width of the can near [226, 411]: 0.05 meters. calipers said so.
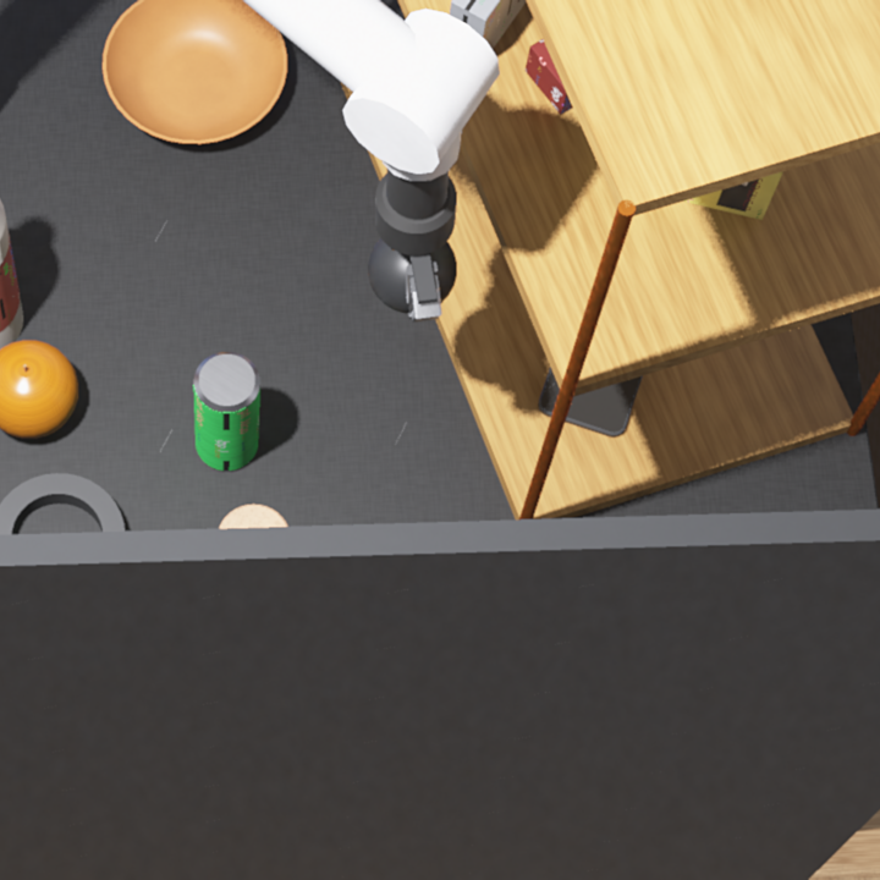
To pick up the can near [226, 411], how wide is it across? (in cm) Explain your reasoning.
Physical size = 5.0 cm (your figure)
There's nothing to calculate: the width is 5.0 cm.
